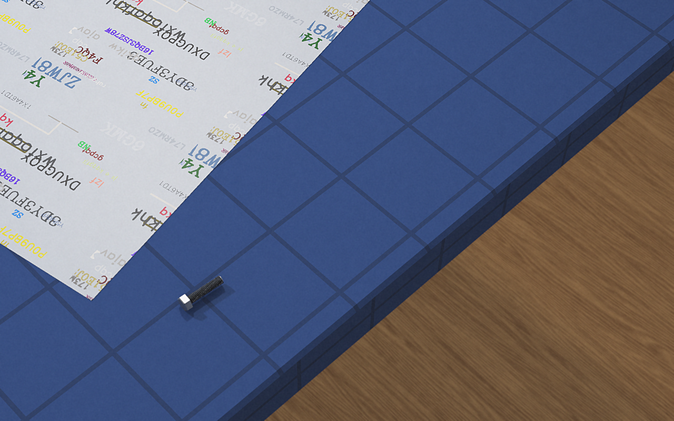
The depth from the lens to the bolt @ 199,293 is 51 cm.
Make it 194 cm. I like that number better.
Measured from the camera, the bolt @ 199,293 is 51 cm away.
